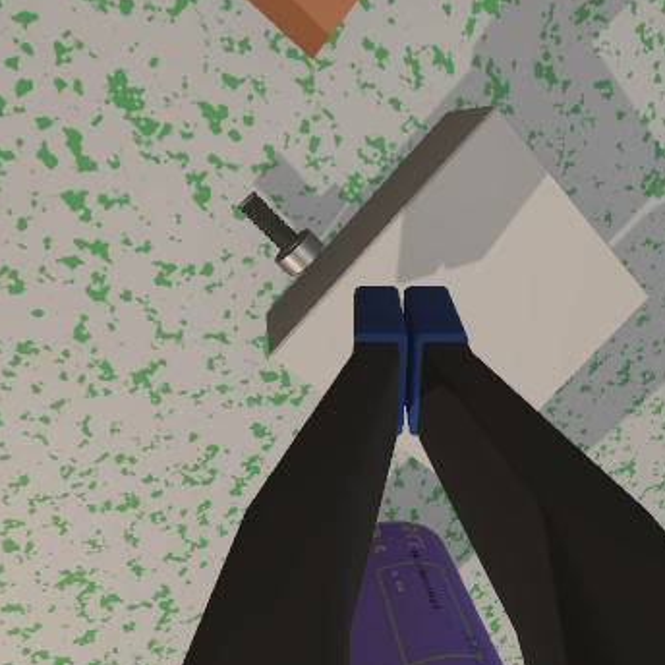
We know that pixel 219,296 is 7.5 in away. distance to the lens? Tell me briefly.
Depth: 7.5 in.
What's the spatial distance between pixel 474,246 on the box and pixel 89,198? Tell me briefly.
5.7 in
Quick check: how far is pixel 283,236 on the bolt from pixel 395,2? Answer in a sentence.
It comes to 3.9 in.
